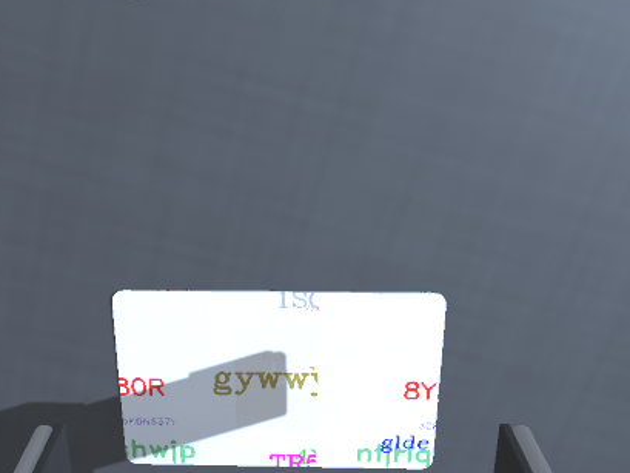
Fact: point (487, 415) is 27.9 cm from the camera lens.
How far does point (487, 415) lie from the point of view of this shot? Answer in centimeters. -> 27.9 cm
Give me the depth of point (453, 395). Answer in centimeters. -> 27.6 cm
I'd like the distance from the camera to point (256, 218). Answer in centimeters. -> 24.9 cm
